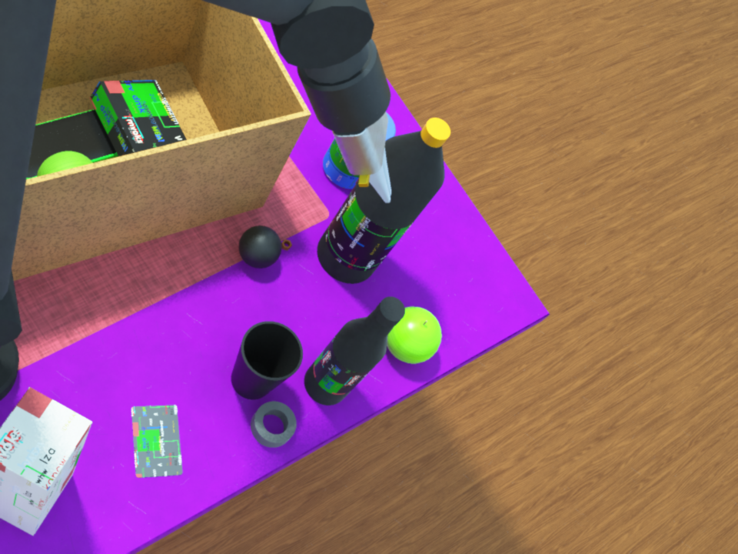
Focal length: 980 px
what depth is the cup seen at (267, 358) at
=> 1225 millimetres
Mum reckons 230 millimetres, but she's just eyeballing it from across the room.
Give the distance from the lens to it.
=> 1225 millimetres
